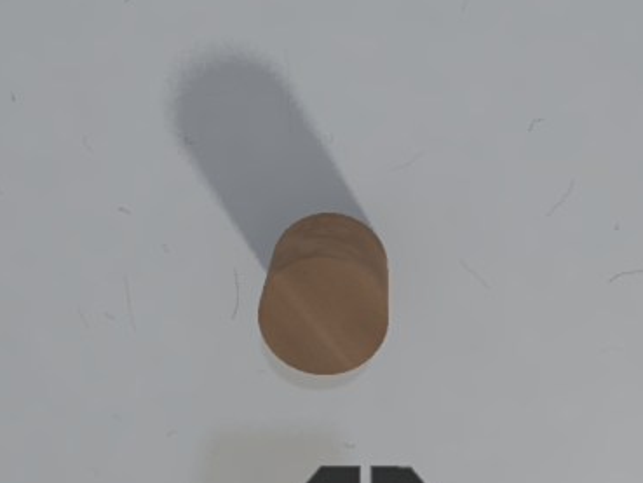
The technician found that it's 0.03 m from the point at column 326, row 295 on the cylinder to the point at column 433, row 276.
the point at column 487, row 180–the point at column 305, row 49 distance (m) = 0.04
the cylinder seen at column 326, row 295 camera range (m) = 0.17
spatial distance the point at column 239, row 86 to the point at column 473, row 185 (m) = 0.05
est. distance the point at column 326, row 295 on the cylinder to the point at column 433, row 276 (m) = 0.03
